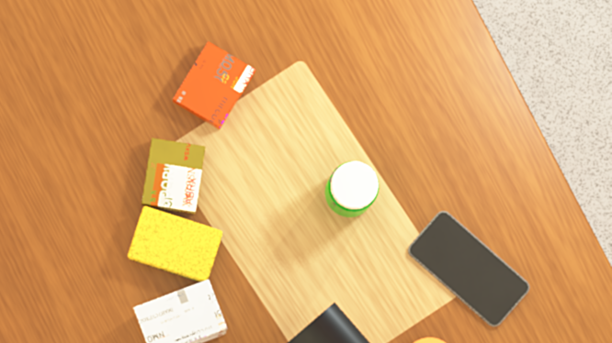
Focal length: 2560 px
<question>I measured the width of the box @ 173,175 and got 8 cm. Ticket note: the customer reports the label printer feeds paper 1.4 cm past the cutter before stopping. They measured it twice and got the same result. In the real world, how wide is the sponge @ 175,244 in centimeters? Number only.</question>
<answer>8</answer>
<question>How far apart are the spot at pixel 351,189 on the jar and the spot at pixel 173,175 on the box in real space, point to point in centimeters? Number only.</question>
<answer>28</answer>
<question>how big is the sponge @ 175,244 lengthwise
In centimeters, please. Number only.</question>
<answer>12</answer>
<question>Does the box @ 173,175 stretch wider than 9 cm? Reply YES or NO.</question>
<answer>NO</answer>
